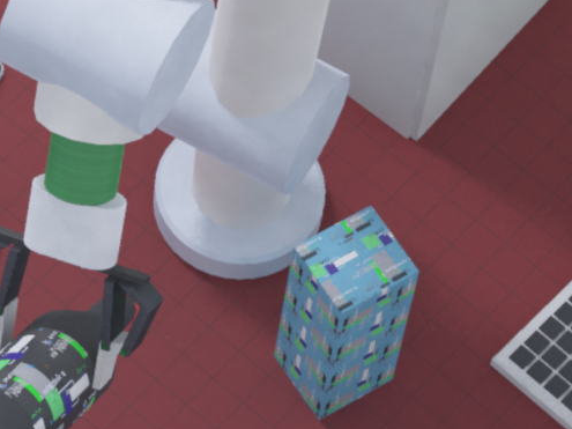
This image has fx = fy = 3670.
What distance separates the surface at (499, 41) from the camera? 3.16 m from the camera.
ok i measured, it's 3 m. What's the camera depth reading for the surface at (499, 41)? 3 m from the camera.
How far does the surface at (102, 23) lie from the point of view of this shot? 2.42 m from the camera.
